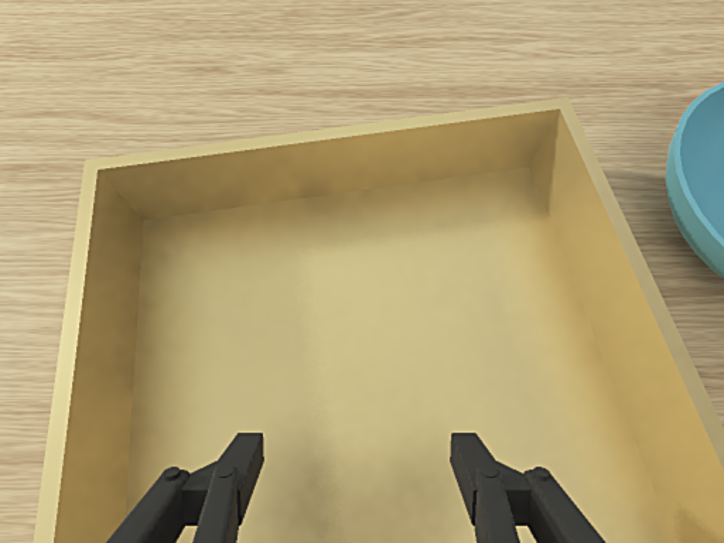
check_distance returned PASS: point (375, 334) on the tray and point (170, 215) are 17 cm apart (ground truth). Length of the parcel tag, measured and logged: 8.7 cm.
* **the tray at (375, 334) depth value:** 27.6 cm
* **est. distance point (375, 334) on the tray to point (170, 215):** 17 cm
